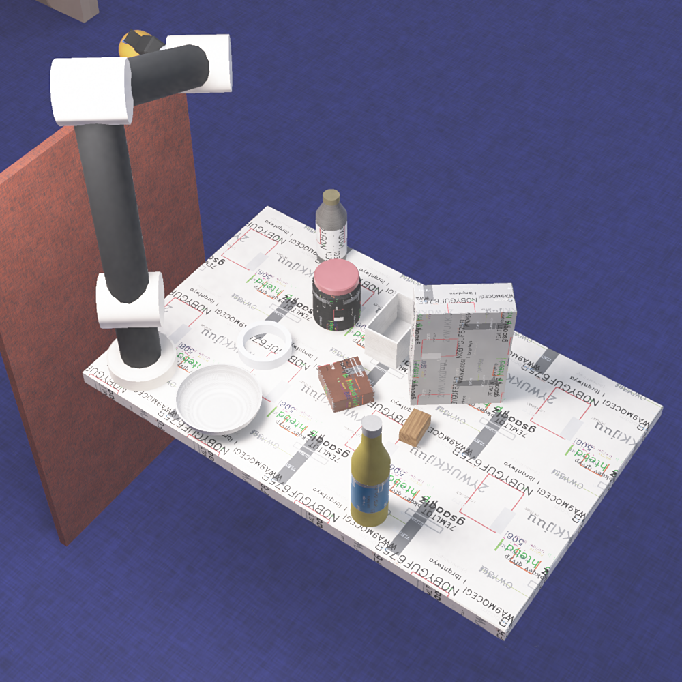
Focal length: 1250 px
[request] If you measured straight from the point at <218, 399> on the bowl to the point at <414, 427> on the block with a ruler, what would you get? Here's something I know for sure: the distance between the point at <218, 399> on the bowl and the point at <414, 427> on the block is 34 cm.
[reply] 34 cm
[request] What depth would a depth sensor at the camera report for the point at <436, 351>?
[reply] approximately 202 cm
